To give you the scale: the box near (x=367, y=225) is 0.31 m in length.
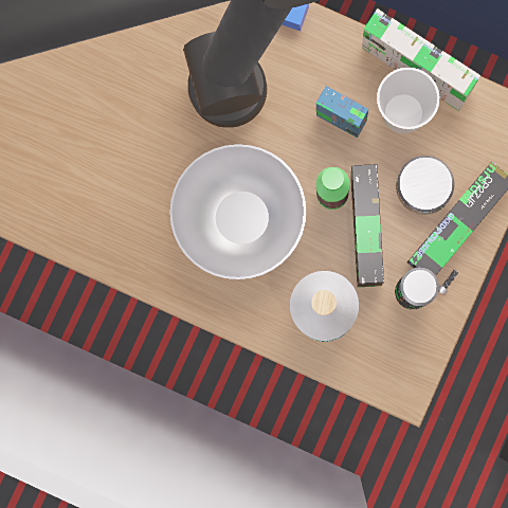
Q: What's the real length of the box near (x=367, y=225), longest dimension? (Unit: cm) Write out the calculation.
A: True size = 31.0 cm, as given
There's nothing to calculate: the length is 31.0 cm.
